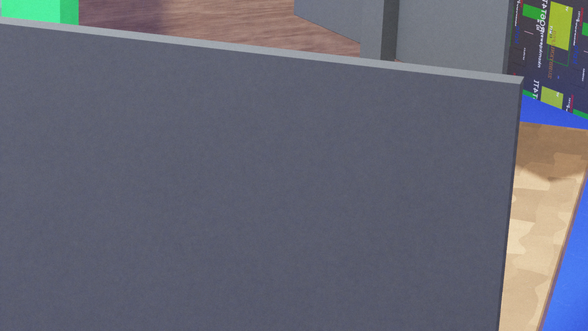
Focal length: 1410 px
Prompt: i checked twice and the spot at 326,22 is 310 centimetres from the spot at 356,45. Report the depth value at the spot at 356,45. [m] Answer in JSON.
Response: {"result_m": 5.11}

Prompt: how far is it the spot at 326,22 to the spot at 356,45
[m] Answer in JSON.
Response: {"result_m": 3.1}

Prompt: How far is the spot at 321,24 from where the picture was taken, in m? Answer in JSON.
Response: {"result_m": 2.04}

